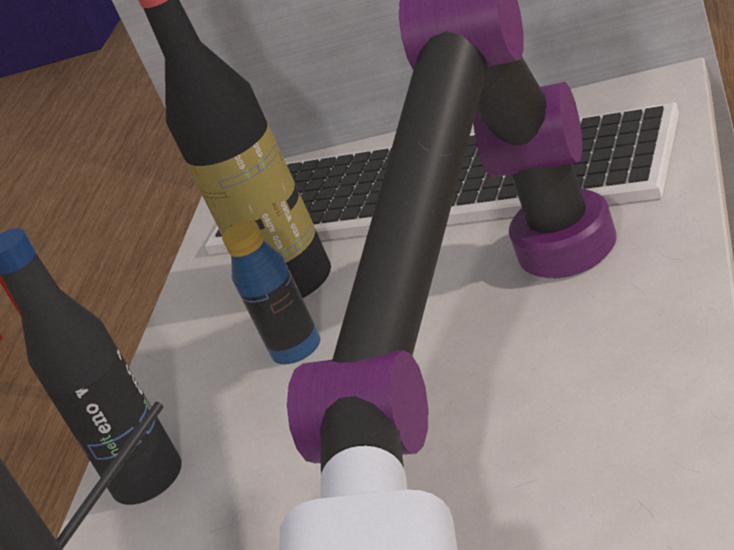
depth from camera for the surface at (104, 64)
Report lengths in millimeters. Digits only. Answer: 3786
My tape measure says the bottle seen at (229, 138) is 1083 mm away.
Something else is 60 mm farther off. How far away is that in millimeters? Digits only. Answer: 1143
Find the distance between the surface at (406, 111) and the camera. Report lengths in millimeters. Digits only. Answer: 873
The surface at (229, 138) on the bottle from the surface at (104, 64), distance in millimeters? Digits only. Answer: 2818
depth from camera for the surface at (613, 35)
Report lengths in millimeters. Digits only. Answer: 1262
